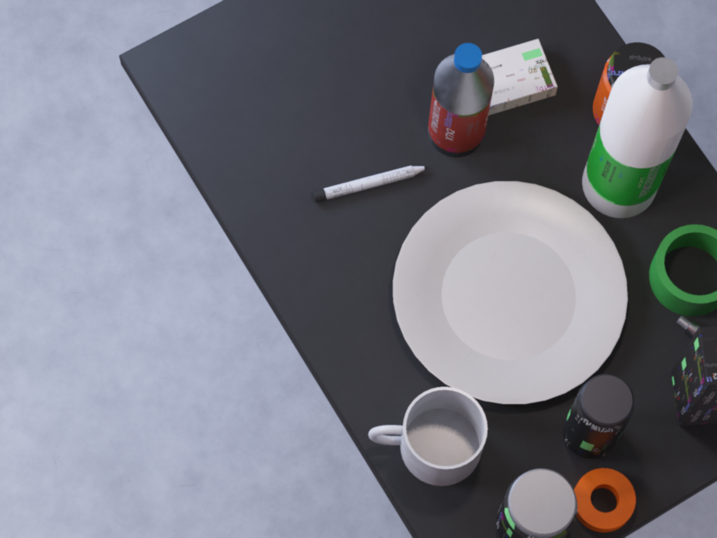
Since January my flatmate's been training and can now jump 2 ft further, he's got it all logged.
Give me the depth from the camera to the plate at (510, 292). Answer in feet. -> 7.1 ft.
